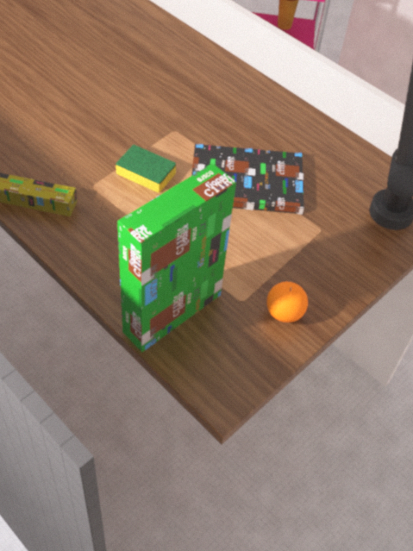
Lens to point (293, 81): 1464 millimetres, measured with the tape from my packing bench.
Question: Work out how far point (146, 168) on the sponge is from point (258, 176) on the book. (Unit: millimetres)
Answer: 203 millimetres

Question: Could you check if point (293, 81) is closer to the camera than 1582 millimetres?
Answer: yes

